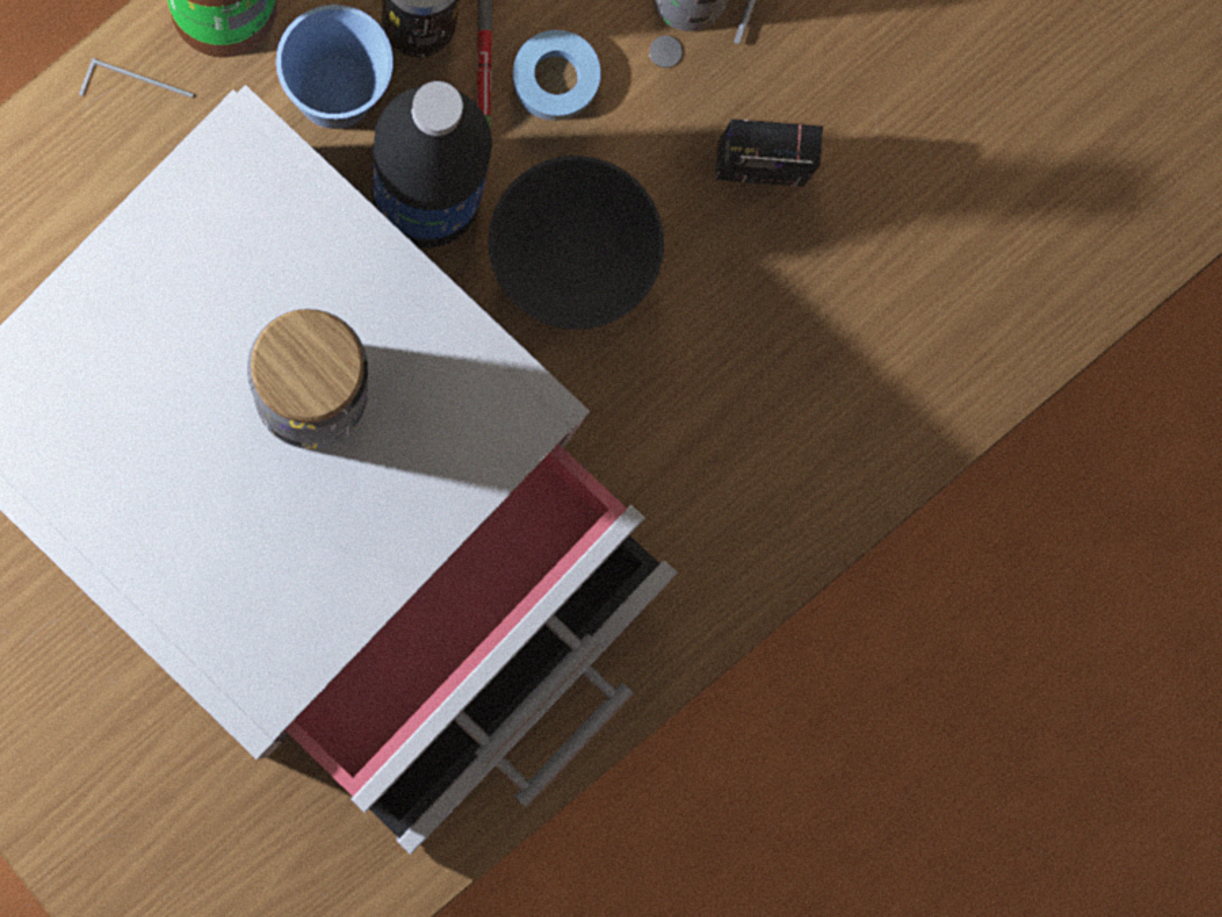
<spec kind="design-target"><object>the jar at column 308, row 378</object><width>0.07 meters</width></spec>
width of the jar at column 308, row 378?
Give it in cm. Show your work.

Depth ~ 178.0 cm
Opposite edges: (249, 379), (367, 379)
Apparent size = 367 - 249 = 118 px
Focal length ~ 3080 px
Physical size = depth * apparent size / focal length = 178.0 * 118 / 3080 = 6.8 cm
